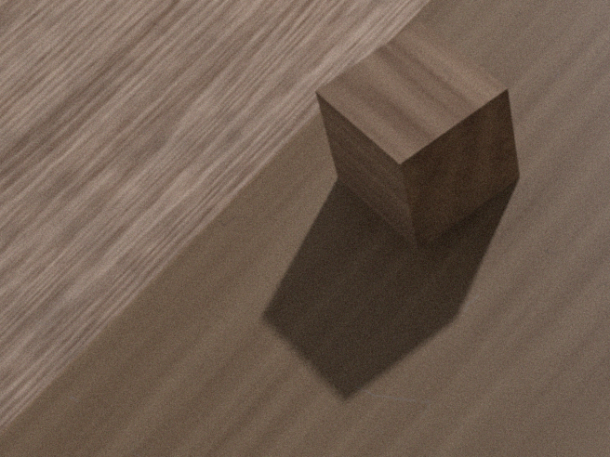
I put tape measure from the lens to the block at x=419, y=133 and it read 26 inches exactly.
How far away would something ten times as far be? 260 inches
